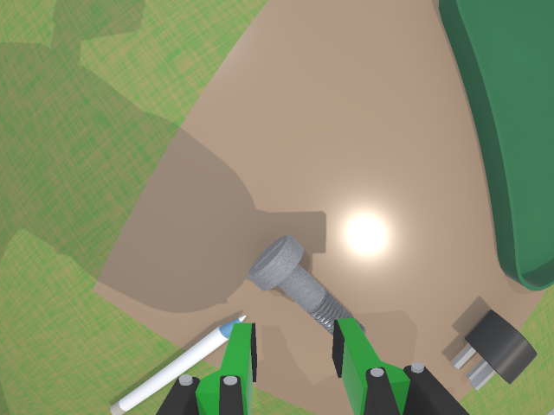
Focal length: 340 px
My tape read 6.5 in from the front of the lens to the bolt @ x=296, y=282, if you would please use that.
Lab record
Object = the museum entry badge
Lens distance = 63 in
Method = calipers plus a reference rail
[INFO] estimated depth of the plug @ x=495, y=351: 6.4 in
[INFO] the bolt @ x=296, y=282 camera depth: 6.5 in
